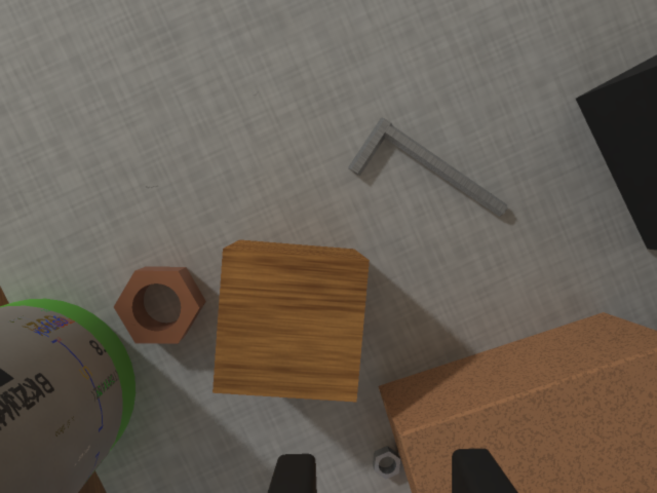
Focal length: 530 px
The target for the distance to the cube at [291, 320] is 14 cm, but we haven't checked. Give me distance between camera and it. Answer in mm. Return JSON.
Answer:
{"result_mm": 158}
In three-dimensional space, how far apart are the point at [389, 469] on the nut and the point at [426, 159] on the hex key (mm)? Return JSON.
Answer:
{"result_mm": 120}
